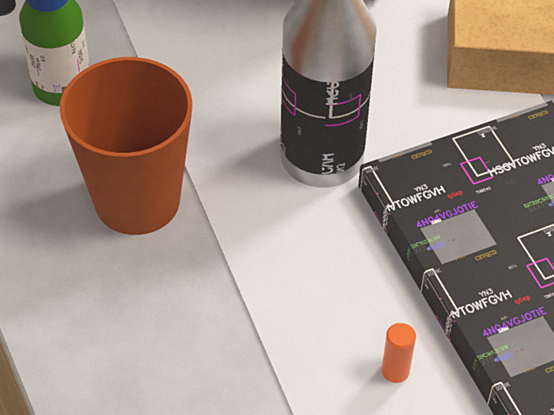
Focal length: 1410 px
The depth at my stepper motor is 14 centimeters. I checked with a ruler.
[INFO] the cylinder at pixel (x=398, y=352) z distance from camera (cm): 88
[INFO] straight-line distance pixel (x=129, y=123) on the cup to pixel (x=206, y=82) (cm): 10
